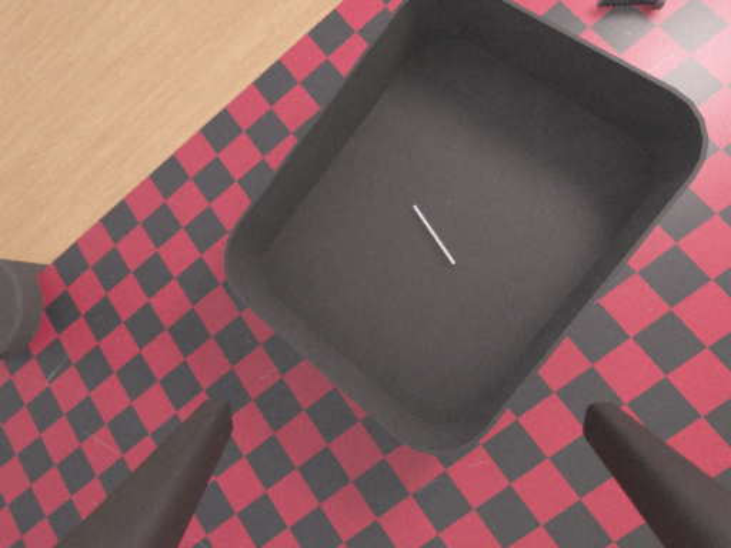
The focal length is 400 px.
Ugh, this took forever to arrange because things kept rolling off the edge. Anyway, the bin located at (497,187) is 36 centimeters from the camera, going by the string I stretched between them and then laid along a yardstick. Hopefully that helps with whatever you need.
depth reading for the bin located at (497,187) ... 36 centimeters
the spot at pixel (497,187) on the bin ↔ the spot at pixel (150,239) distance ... 36 centimeters
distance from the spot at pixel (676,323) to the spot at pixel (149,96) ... 162 centimeters
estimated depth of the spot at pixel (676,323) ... 32 centimeters
